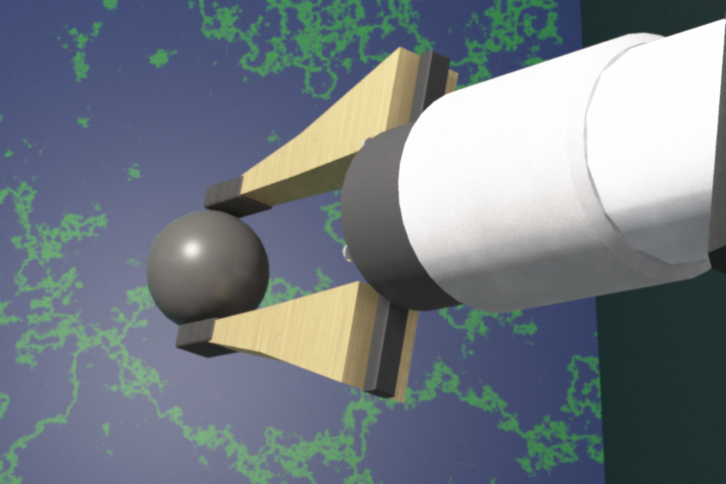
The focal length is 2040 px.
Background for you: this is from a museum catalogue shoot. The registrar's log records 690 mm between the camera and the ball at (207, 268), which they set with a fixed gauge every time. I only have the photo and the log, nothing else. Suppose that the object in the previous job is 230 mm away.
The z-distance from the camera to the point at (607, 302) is 1720 mm.
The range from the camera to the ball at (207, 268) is 690 mm.
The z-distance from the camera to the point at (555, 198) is 519 mm.
